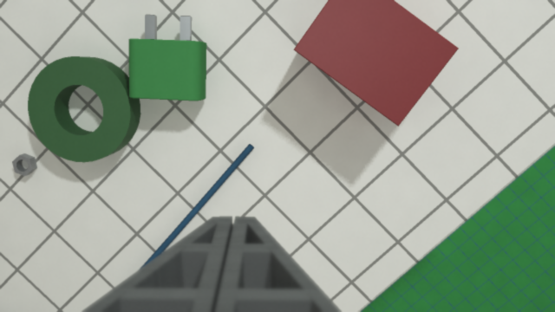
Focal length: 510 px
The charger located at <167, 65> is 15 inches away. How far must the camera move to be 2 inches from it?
13 inches

